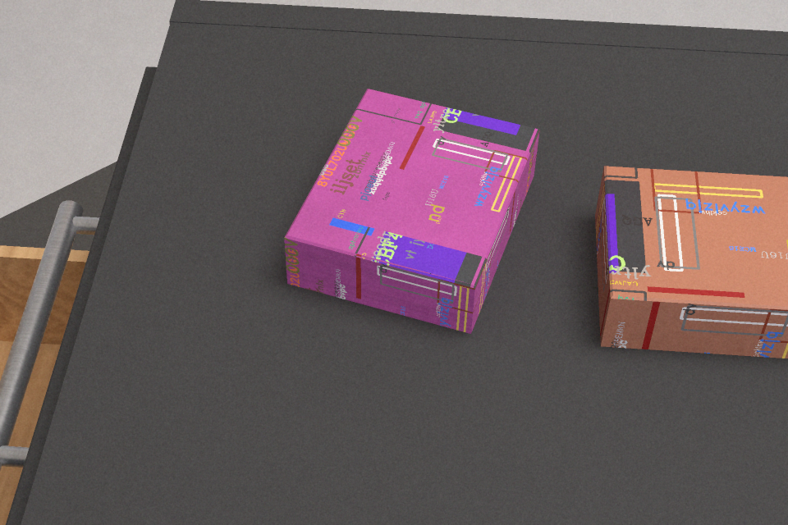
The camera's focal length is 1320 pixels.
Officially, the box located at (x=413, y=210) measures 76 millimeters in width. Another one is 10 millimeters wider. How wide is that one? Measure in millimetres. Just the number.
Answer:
86
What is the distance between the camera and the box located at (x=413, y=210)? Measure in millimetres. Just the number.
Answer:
484
